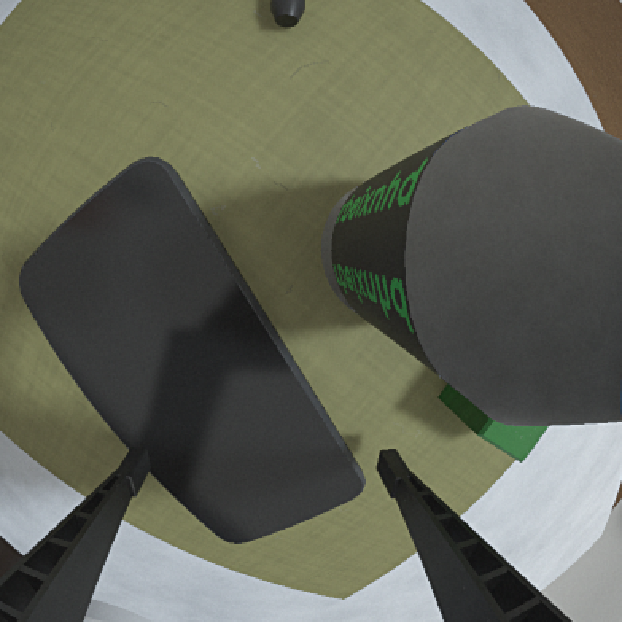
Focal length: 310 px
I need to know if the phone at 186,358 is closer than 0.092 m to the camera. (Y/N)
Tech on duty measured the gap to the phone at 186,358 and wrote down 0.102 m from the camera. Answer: N
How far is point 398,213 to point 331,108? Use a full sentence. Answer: A string stretched from point 398,213 to point 331,108 would measure 0.08 m.
